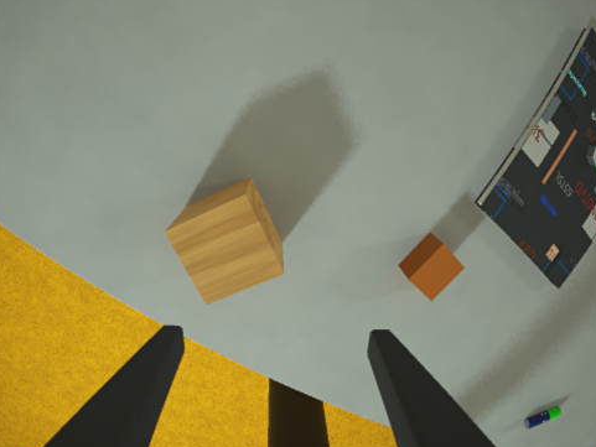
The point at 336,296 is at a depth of 11 inches.
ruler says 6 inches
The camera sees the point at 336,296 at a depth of 6 inches.
